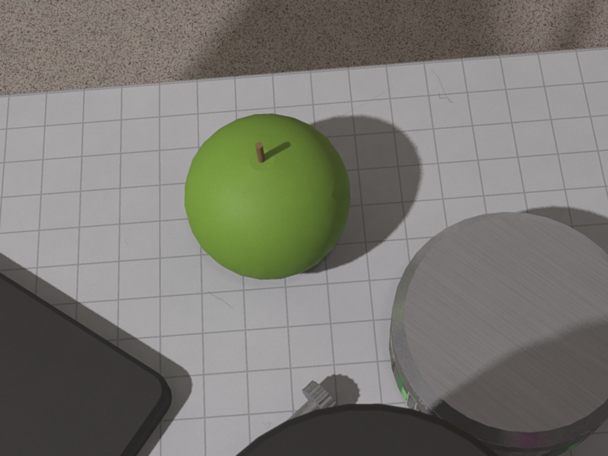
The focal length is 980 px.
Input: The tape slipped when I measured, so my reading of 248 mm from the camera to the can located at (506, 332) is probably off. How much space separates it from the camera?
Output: 331 mm
